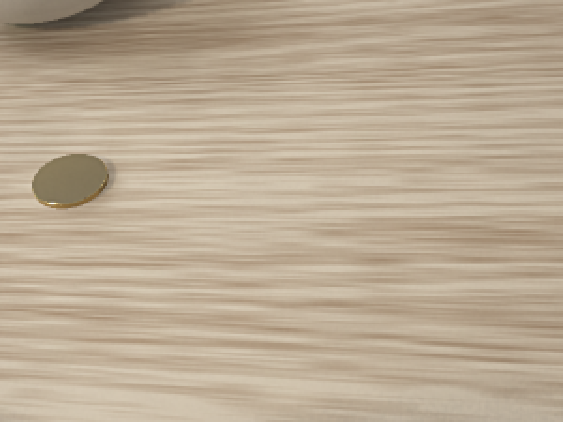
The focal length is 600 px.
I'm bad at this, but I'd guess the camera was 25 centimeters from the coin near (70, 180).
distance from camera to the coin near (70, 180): 18 centimeters
